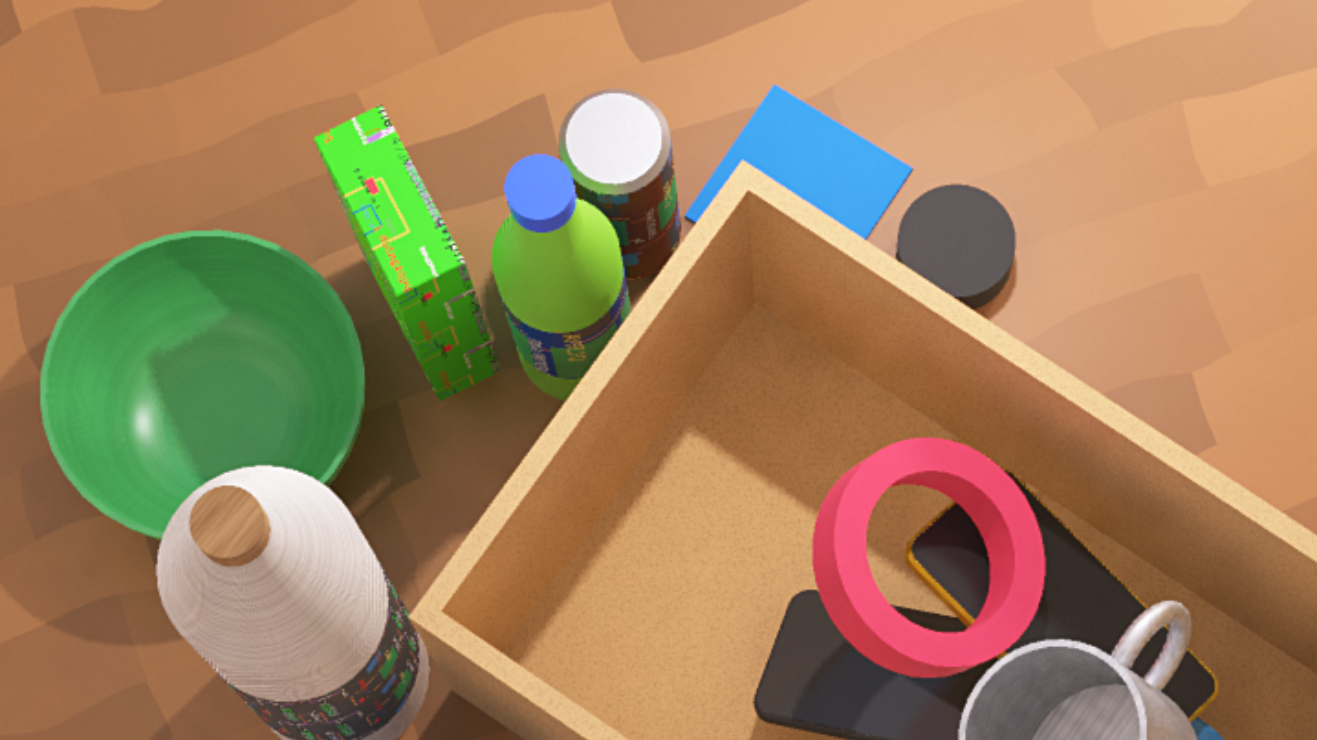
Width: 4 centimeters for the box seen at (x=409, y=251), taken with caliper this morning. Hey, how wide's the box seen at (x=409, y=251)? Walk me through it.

Actual size = 4.0 cm, as given
There's nothing to calculate: the width is 4.0 cm.
